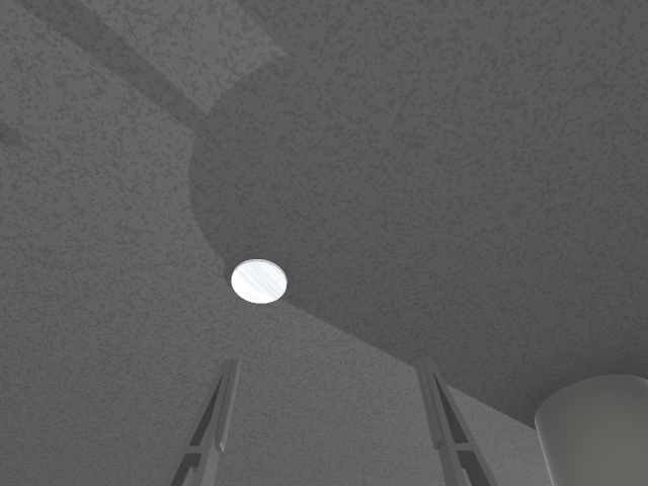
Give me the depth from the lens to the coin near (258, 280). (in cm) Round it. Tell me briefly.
The coin near (258, 280) sits about 16 centimeters away.

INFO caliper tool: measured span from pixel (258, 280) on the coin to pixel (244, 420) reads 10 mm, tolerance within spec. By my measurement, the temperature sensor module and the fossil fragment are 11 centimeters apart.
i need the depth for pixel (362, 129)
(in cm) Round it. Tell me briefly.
It's roughly 12 centimeters from the lens.

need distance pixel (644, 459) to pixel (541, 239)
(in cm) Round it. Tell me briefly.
I get 10 centimeters.

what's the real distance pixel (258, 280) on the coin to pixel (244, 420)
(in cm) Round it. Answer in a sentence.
About 10 centimeters, going by the photo. Is 10 mm a typo?

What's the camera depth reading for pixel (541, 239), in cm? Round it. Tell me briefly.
Approximately 15 centimeters.

